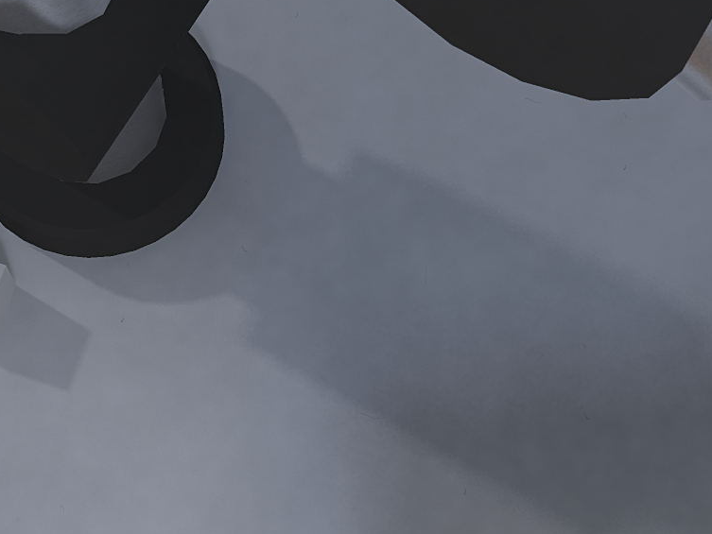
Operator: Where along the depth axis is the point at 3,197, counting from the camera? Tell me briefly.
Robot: The point at 3,197 sits about 861 mm away.
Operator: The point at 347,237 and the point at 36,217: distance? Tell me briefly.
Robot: Somewhere around 156 mm.
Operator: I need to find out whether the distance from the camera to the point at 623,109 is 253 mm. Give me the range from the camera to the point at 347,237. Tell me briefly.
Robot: Maybe 897 mm.
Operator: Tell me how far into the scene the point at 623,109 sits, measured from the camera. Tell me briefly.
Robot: Approximately 923 mm.
